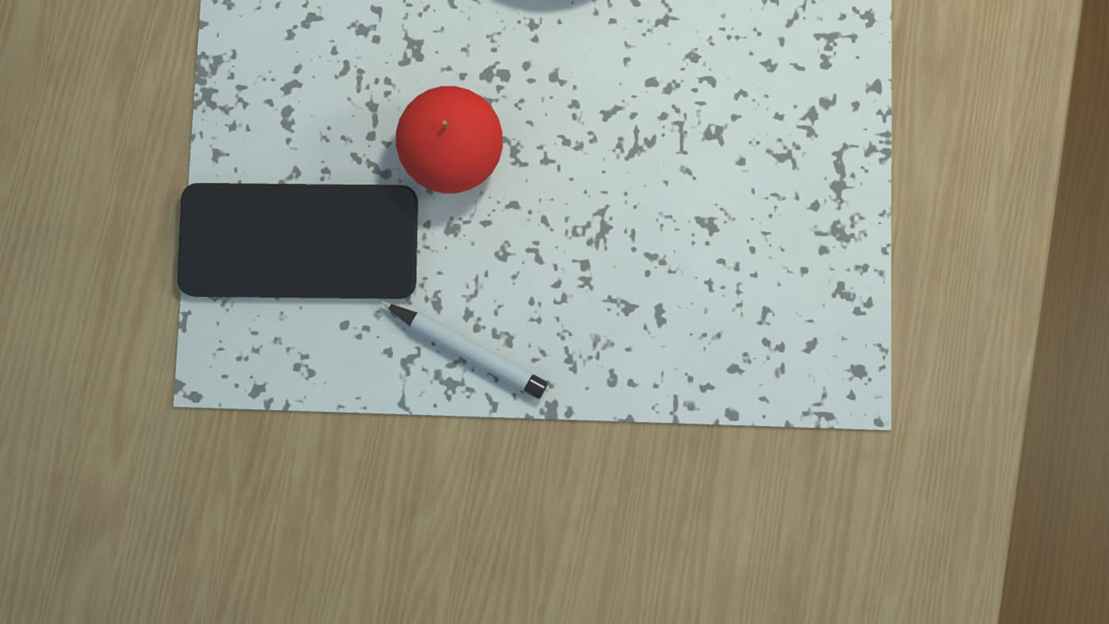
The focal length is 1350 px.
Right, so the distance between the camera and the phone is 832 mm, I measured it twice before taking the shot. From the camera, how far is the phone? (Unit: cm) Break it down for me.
Depth ~ 83.2 cm (as stated)
No estimate is needed, so the answer is 83.2 cm.
